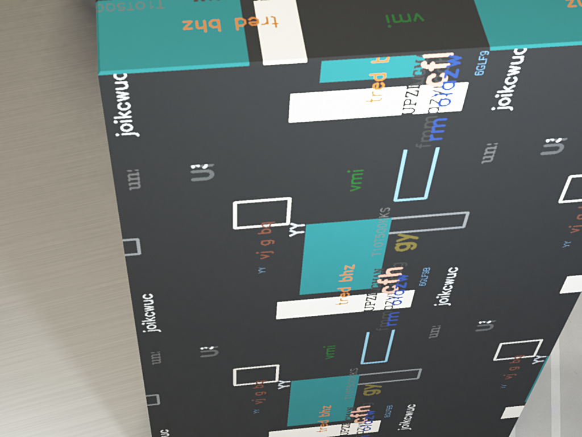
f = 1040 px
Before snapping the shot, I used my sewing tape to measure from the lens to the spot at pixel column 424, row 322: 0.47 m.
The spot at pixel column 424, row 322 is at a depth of 0.47 m.
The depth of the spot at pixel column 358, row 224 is 0.401 m.
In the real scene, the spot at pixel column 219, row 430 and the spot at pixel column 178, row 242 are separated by 0.17 m, point to point.
